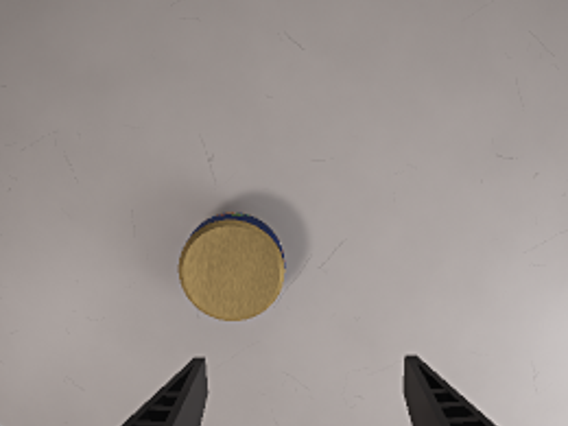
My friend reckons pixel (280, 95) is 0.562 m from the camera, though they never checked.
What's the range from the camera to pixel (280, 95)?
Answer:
~0.457 m.
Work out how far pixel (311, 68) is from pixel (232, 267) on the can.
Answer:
~0.169 m.
